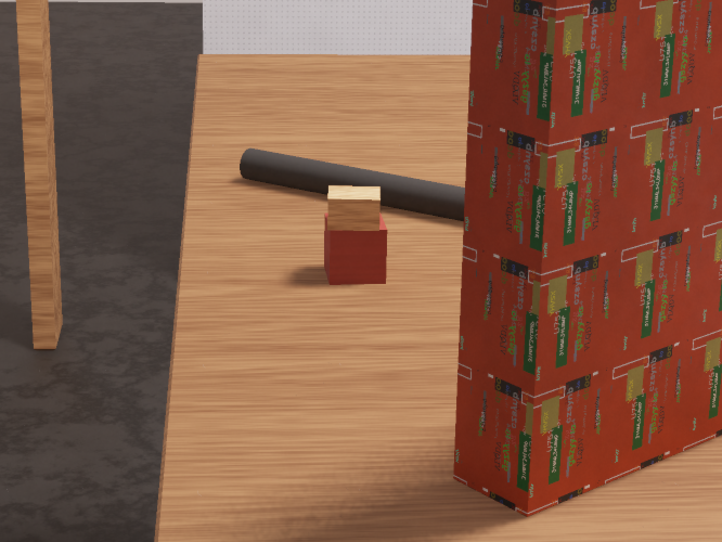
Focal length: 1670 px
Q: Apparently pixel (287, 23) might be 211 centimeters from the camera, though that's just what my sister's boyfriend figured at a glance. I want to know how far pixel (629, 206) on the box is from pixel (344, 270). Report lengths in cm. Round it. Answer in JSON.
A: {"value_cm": 34}
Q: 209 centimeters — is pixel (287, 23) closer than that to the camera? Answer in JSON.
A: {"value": false}
